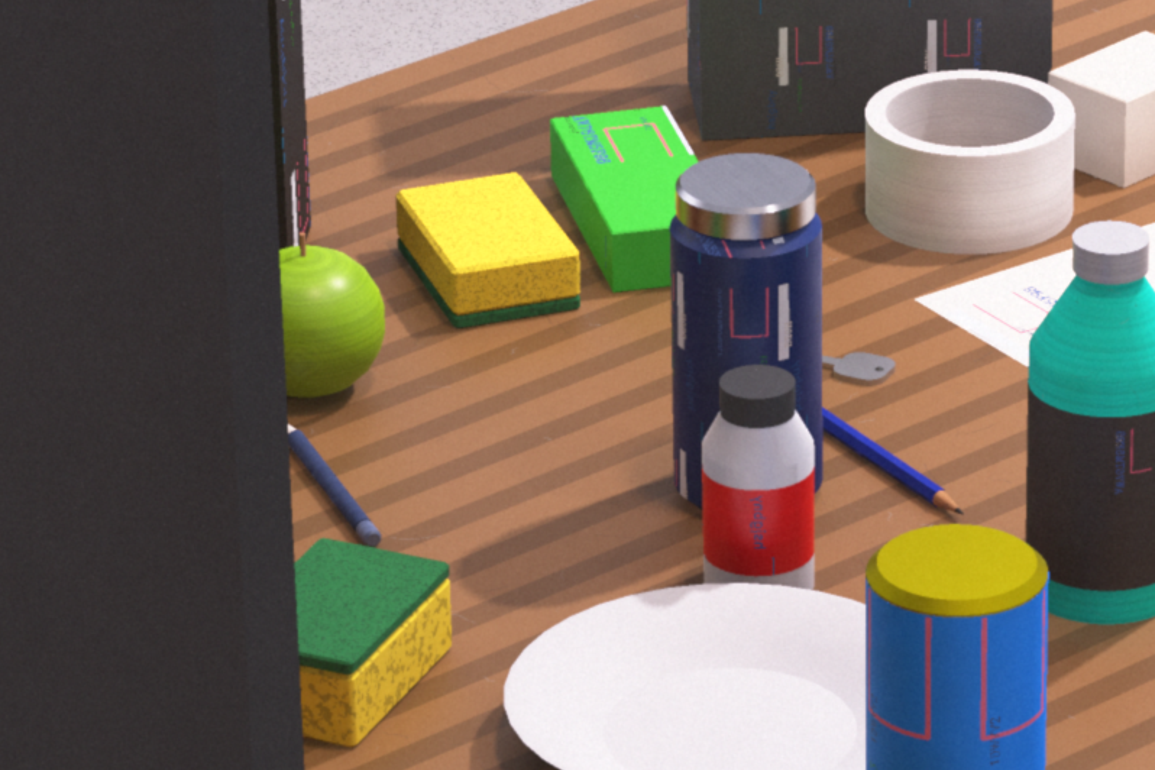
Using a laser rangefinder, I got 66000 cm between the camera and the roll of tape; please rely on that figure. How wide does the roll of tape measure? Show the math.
66000 cm can't be right, so I'll go by the picture.
Distance ~ 276.1 cm
Edge pixels: (866, 162), (1073, 162)
Span in pixels = 1073 - 866 = 207 px
Focal length ~ 6210 px
Physical span = distance * span in pixels / focal length = 276.1 * 207 / 6210 = 9.2 cm
